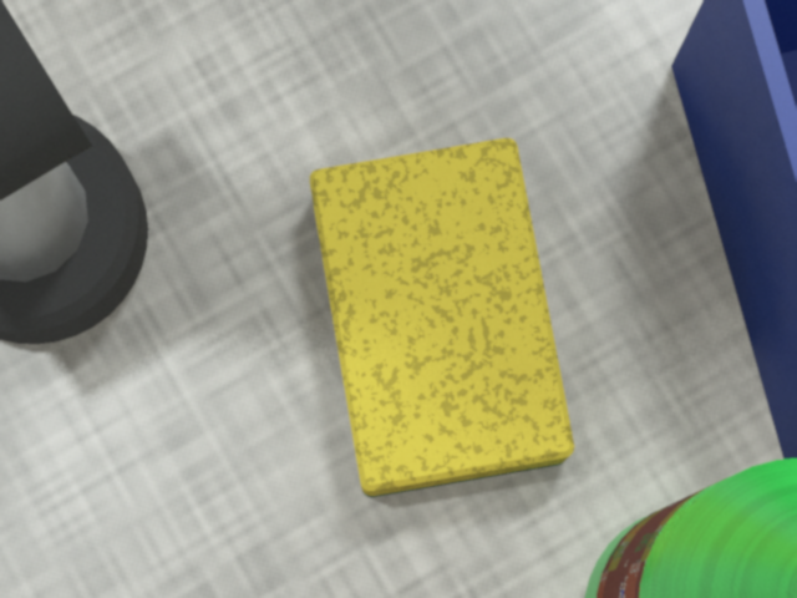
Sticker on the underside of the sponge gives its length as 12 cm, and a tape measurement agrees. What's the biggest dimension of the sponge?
12 cm end to end.
